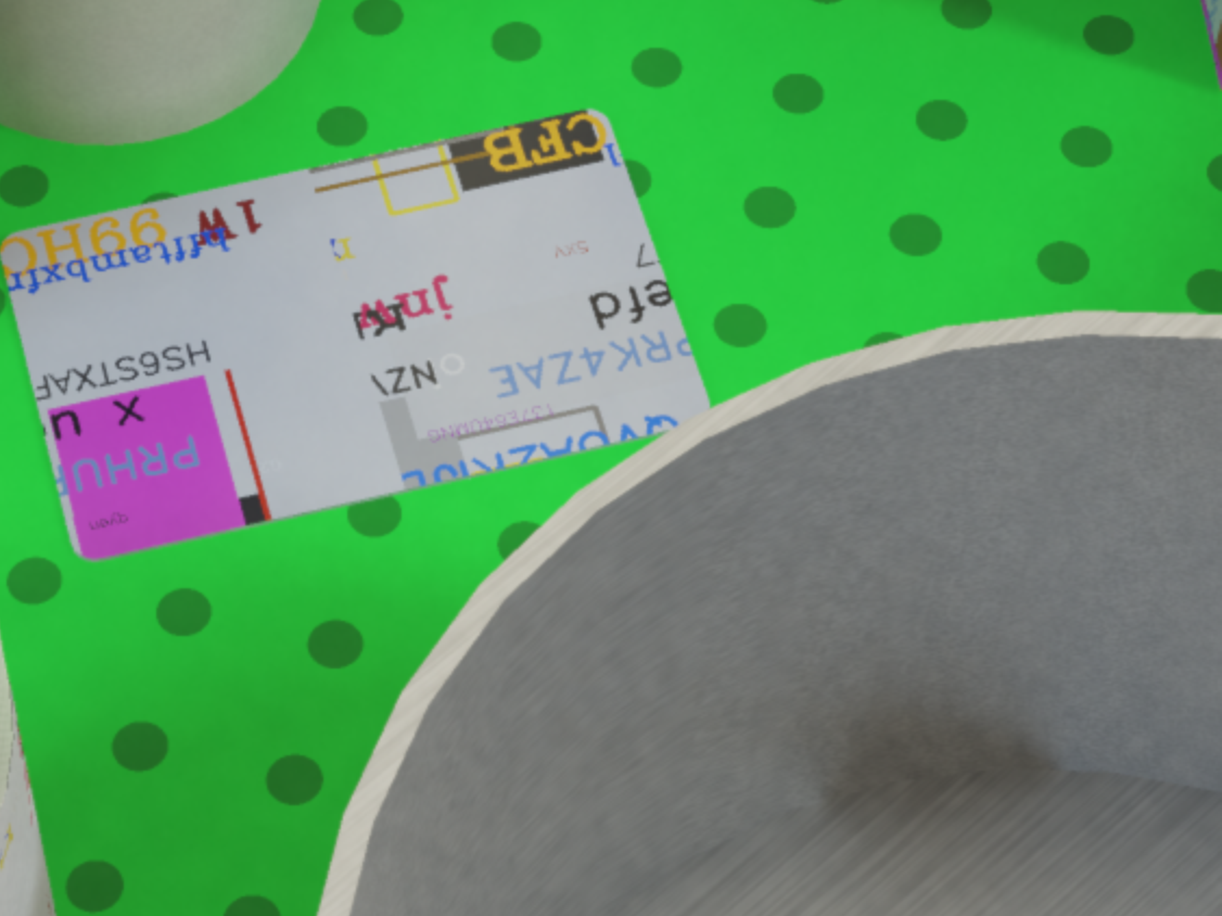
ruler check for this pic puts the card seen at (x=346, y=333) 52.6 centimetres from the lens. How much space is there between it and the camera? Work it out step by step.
Depth ≈ 52.6 cm (your figure)
There's nothing to calculate: the depth is 52.6 cm.
